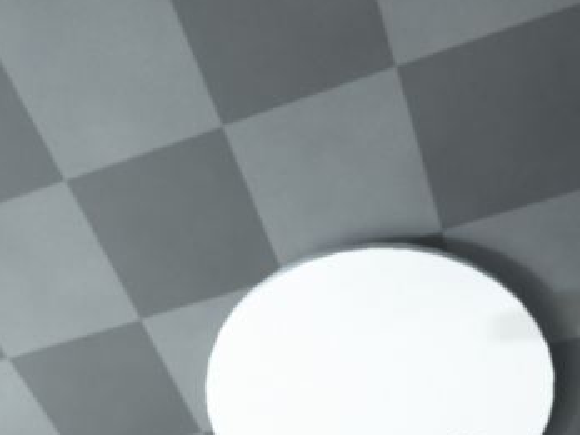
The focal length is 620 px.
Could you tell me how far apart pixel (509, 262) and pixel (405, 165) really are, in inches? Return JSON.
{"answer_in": 1.6}
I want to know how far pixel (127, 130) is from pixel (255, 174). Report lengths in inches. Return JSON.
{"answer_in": 1.3}
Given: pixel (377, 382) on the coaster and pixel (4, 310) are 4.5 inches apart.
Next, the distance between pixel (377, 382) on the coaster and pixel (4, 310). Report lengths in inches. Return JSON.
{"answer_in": 4.5}
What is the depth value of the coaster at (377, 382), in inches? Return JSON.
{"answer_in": 7.2}
